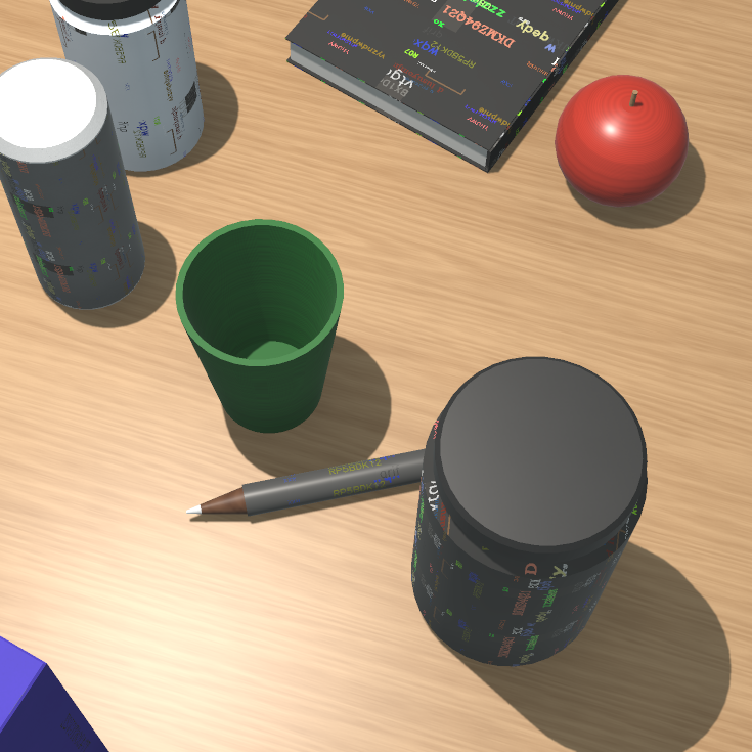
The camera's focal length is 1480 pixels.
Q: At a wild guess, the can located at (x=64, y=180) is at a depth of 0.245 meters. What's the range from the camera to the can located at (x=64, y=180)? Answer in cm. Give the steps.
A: True size ≈ 5.1 cm
Edge pixels: (10, 204), (122, 162)
Size in pixels = √((122 − 10)² + (204 − 162)²) = 120 px
Distance from the camera = focal length × true size ÷ size in pixels = 1480 × 5.1 ÷ 120 = 62.9 cm
